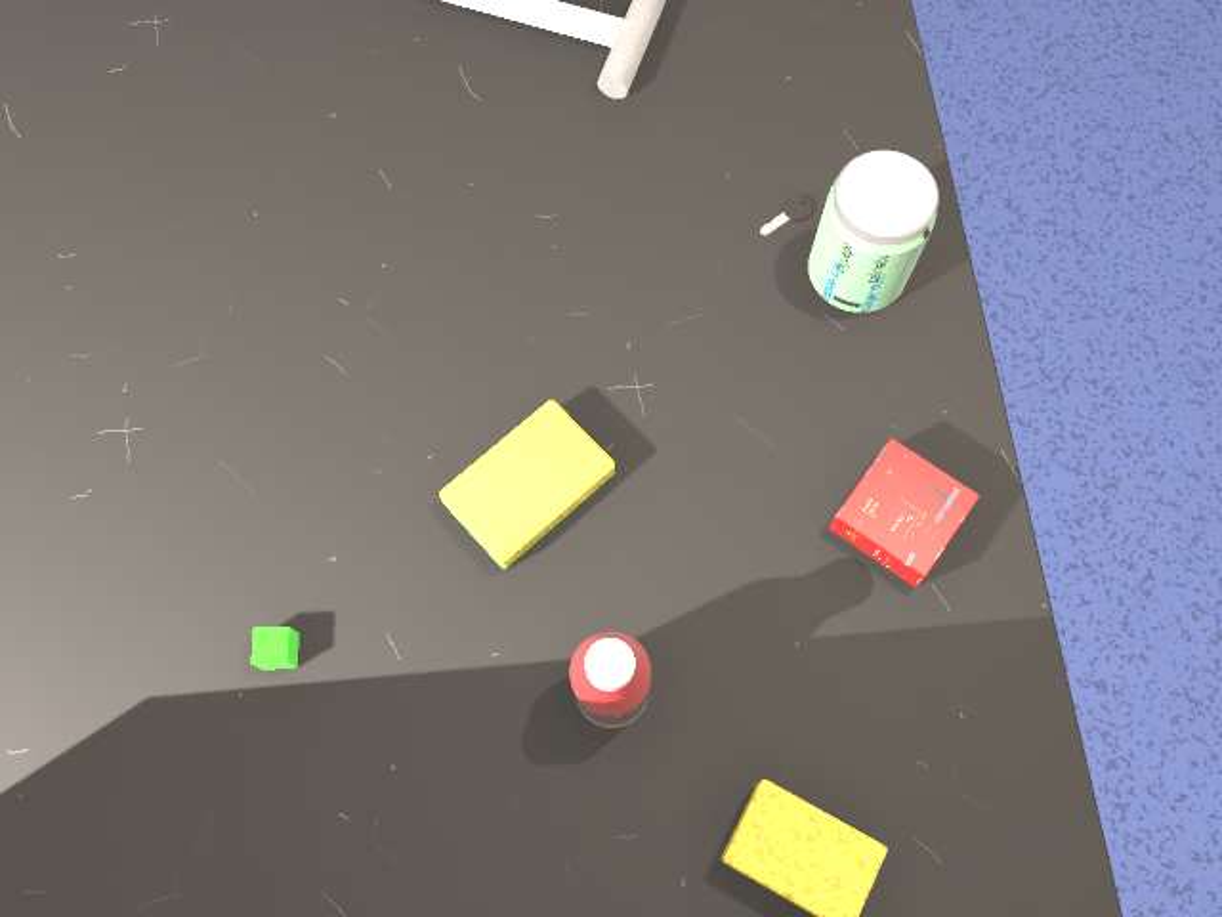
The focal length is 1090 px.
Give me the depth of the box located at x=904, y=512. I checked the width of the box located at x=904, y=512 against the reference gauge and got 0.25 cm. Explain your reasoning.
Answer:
0.25 cm can't be right, so I'll go by the picture.
True size ~ 7.3 cm
Edges: (860, 482), (948, 542)
Apparent size = sqrt((948 - 860)**2 + (542 - 482)**2) = 107 px
Depth = focal length * true size / apparent size = 1090 * 7.3 / 107 = 74.4 cm
